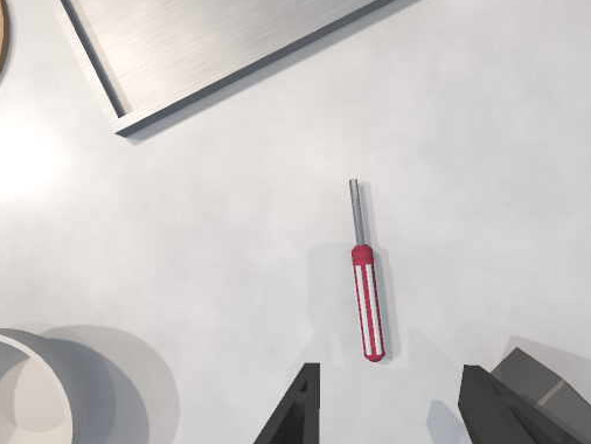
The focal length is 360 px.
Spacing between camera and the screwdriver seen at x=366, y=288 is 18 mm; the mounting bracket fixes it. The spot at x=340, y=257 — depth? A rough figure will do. 19 cm
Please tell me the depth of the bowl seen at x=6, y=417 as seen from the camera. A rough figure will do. 21 cm
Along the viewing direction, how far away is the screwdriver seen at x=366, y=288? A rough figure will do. That 18 mm doesn't fit this picture. I'd estimate 18 cm.
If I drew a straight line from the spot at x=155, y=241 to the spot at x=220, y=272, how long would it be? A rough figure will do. 4 cm
